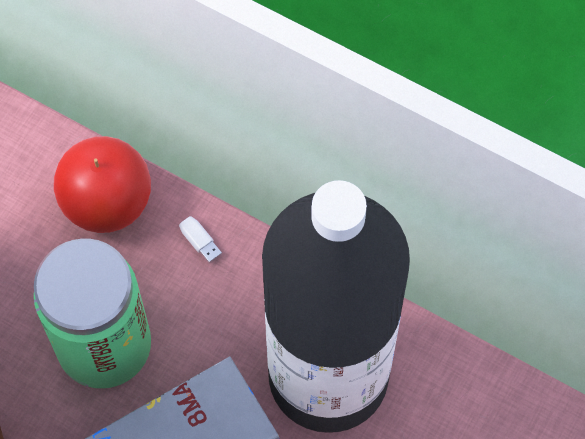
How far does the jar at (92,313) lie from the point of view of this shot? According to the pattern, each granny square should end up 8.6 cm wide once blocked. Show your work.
True size ≈ 6.7 cm
Edges: (44, 329), (141, 297)
Size in the image = √((141 − 44)² + (329 − 297)²) = 102 px
Focal length ≈ 1590 px
Depth = focal length × true size ÷ size in the image = 1590 × 6.7 ÷ 102 = 104.4 cm
